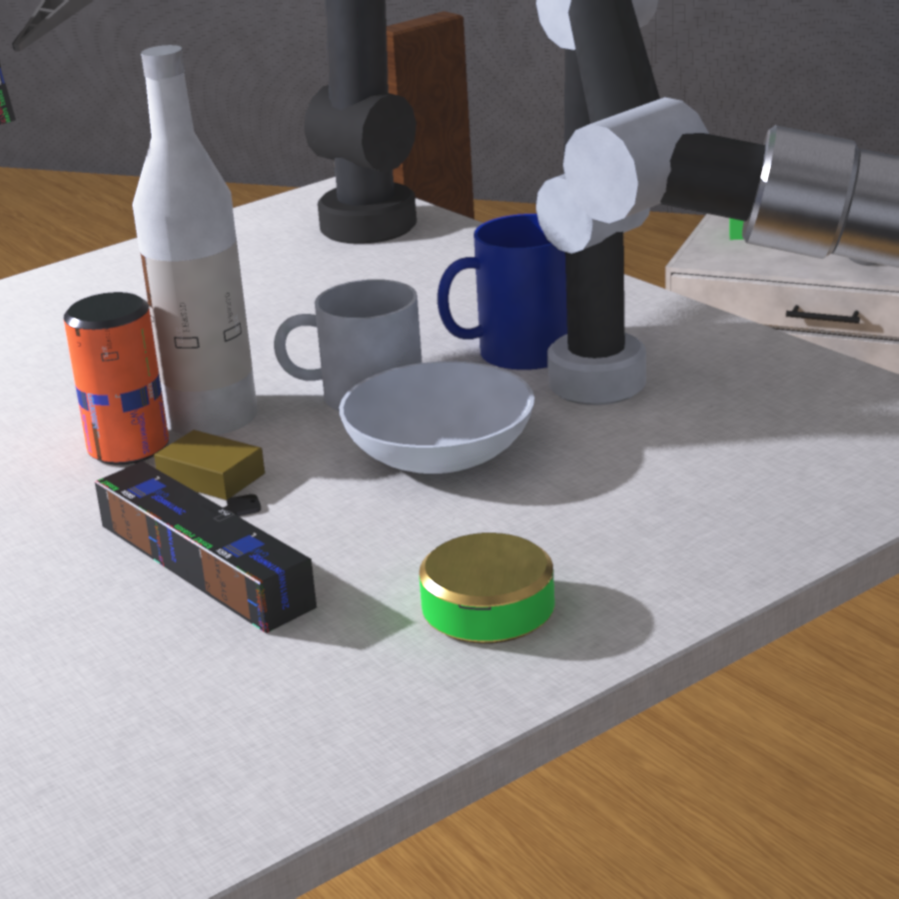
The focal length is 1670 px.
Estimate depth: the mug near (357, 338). about 1.31 meters
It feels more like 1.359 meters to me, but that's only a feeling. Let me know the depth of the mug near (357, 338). about 1.31 meters
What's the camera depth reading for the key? about 1.221 meters
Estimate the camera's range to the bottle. about 1.269 meters
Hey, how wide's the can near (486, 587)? about 0.082 meters
